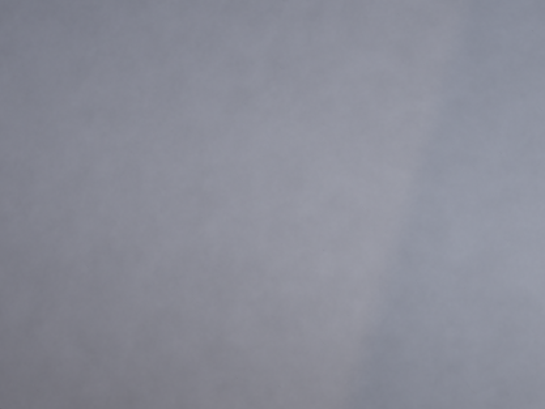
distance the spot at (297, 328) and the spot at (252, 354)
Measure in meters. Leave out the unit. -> 0.08
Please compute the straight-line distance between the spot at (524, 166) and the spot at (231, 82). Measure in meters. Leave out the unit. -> 0.514
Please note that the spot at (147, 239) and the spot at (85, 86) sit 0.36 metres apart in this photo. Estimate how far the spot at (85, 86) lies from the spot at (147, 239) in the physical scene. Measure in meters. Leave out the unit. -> 0.36
